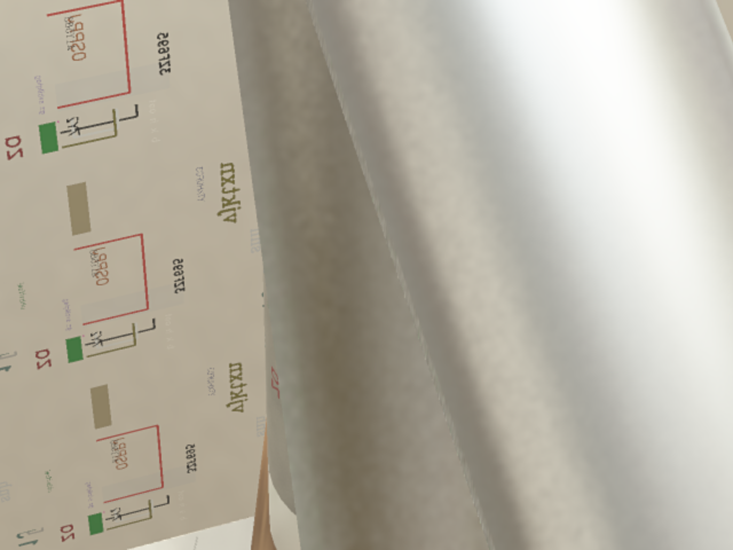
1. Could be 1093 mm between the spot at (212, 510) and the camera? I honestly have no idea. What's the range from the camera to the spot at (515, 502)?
About 351 mm.
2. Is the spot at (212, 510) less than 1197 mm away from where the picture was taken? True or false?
False.
